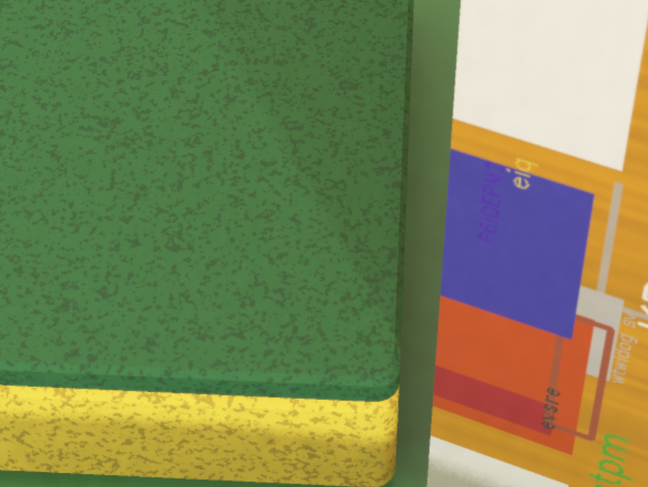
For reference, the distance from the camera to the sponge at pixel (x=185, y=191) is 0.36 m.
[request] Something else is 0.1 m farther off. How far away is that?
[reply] That comes to 0.46 m.
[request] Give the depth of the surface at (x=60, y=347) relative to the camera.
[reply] The depth is 0.338 m.
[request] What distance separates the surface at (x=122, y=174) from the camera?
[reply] That's 0.363 m.
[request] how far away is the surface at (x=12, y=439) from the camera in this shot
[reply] The depth is 0.352 m.
